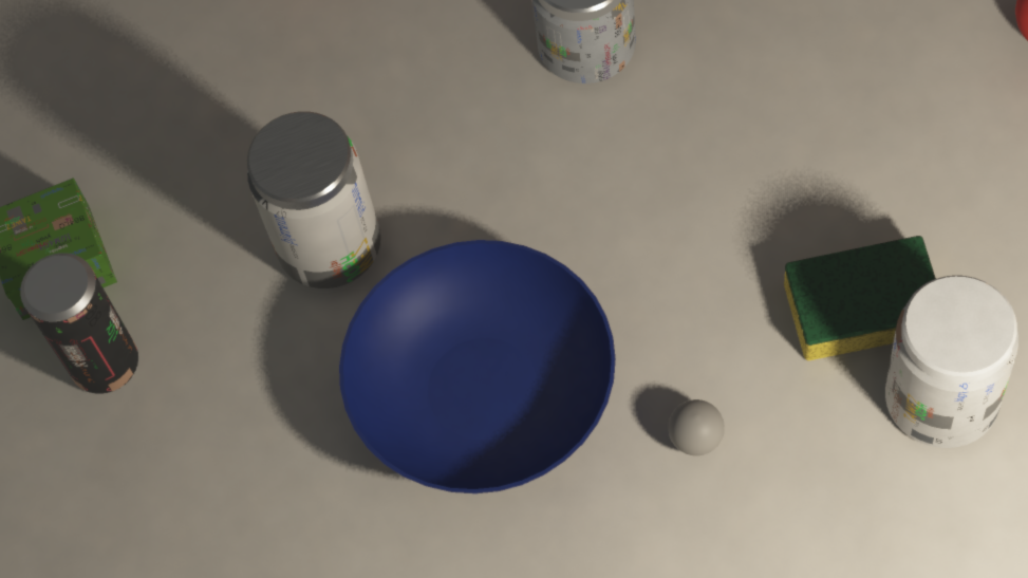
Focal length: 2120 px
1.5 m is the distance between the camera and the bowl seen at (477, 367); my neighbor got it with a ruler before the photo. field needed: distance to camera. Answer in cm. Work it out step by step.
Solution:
Distance from the camera ≈ 150.0 cm, as given
There's nothing to calculate: the depth is 150.0 cm.
